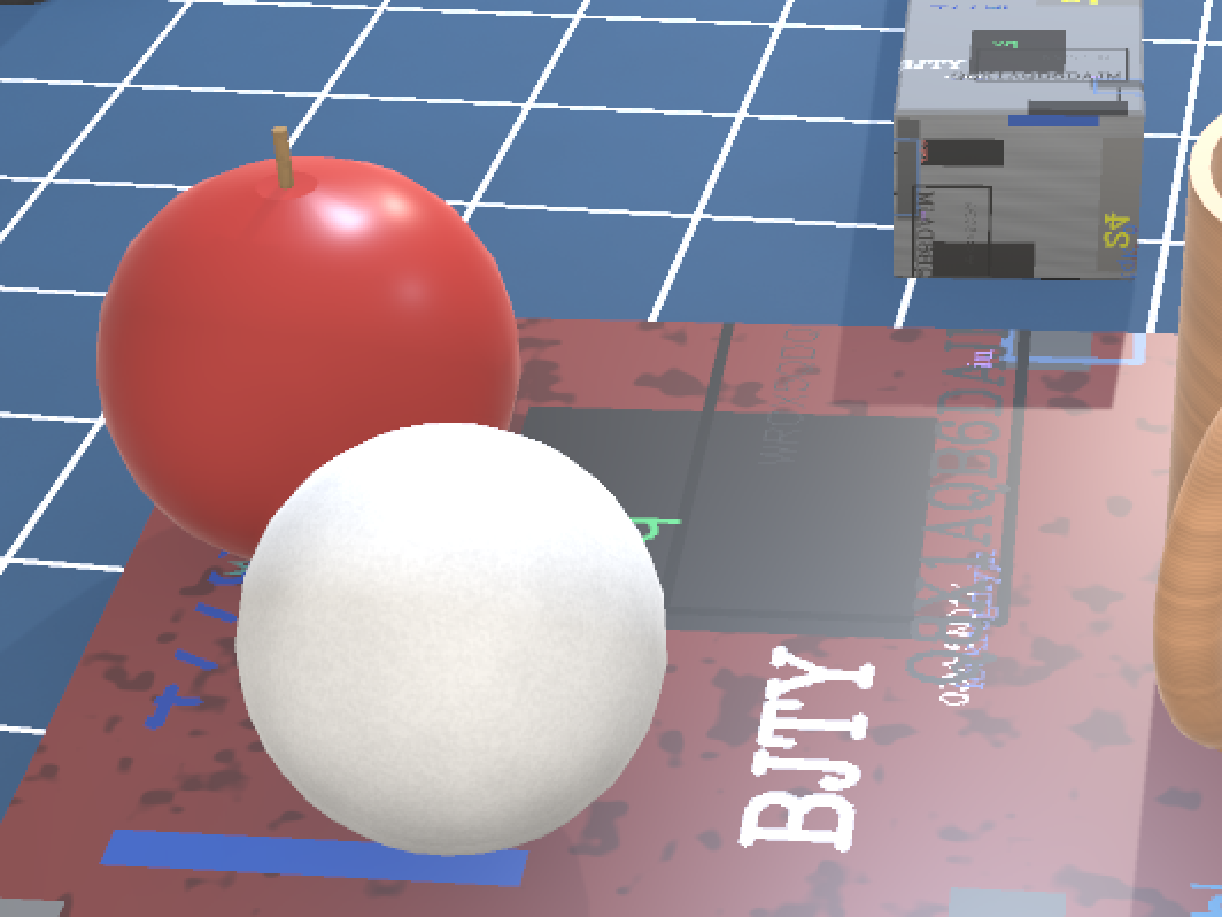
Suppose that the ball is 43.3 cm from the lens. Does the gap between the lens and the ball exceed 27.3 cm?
yes
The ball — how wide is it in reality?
about 6.2 cm
